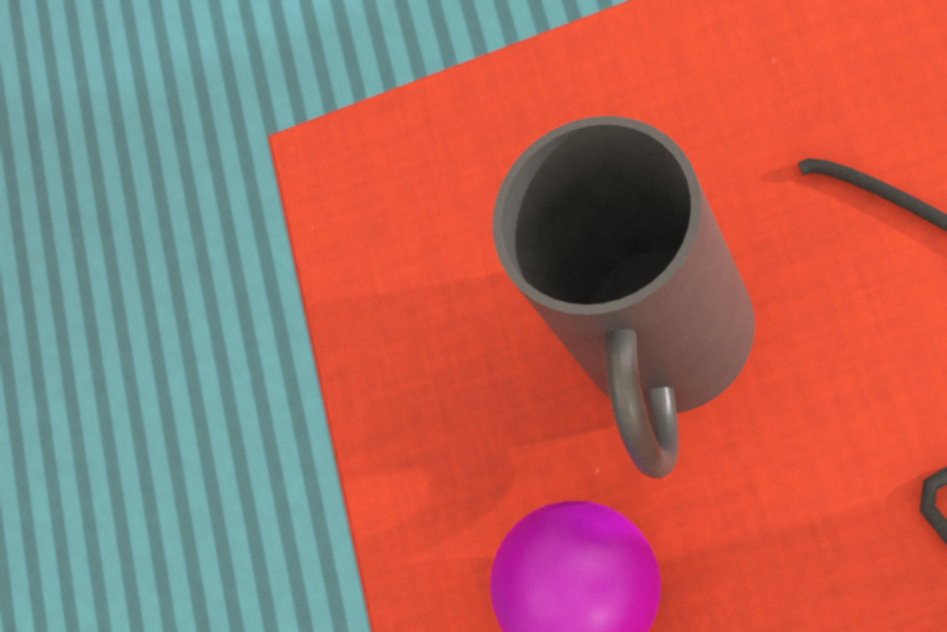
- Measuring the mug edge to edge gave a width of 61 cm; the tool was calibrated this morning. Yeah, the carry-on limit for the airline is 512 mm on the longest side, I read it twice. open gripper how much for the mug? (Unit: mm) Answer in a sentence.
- It looks closer to 61 mm, so I'd double-check that 61 cm.
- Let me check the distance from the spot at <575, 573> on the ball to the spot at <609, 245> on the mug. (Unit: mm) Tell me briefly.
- 128 mm or so.
